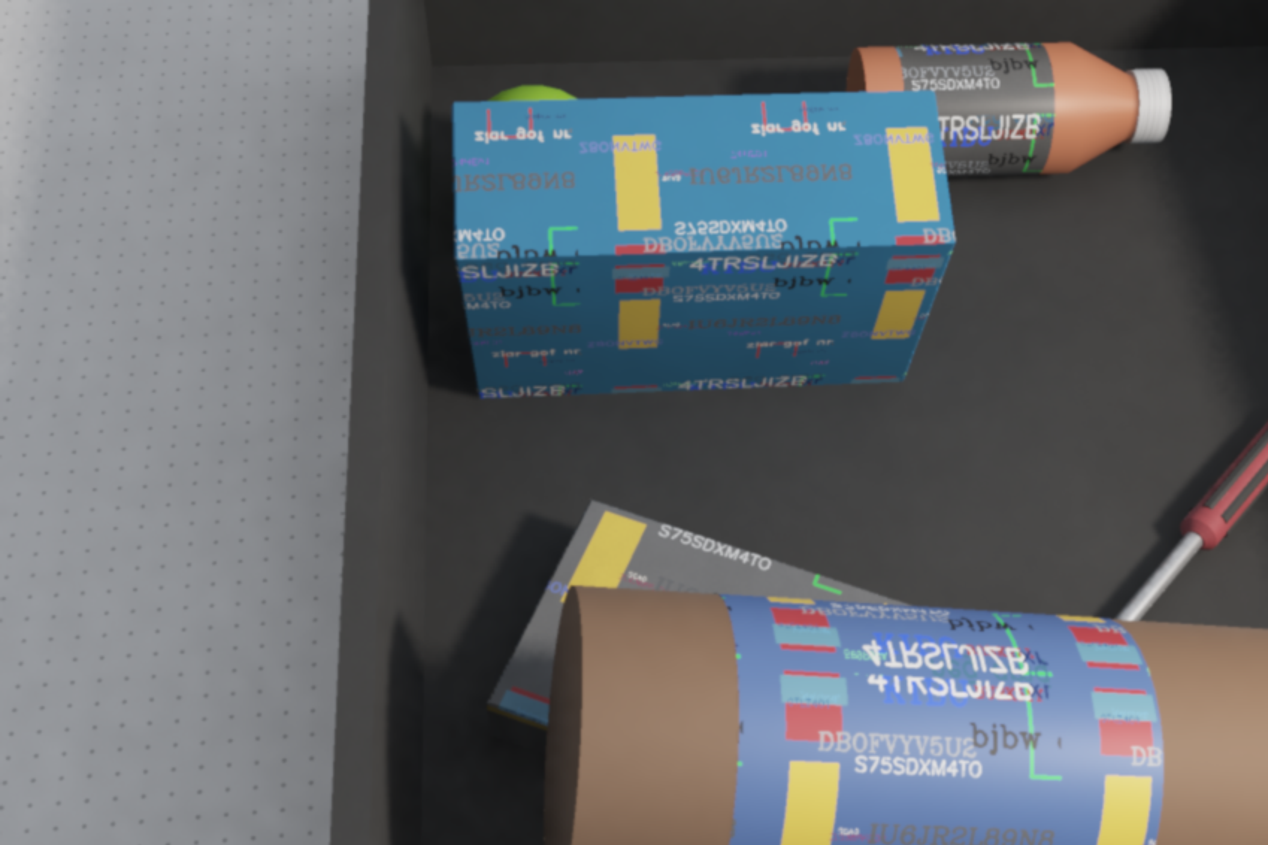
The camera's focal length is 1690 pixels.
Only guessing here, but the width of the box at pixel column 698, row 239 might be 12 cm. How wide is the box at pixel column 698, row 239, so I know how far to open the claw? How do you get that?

Distance from the camera ≈ 55.1 cm
Endpoints: (456, 250), (953, 237)
Size in pixels = √((953 − 456)² + (250 − 237)²) = 497 px
True size = distance from the camera × size in pixels ÷ focal length = 55.1 × 497 ÷ 1690 = 16.2 cm
